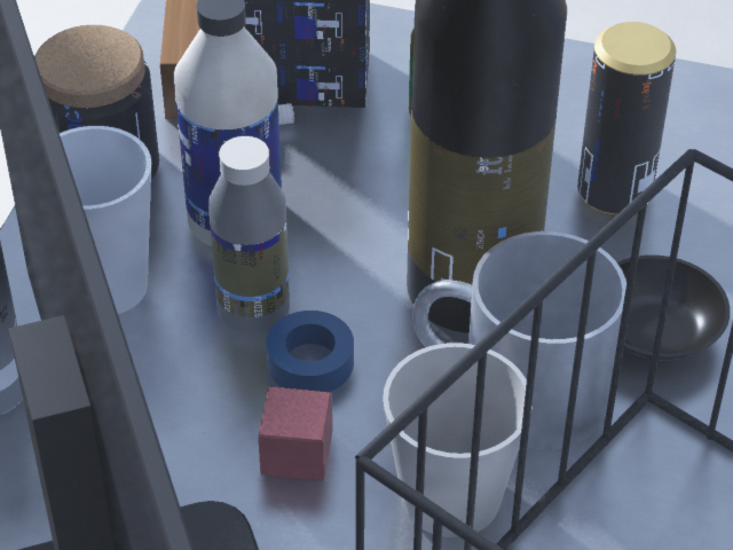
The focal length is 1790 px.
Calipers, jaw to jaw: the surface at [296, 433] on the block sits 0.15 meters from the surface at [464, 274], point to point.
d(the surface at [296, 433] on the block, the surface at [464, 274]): 0.15 meters
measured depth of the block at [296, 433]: 1.016 meters
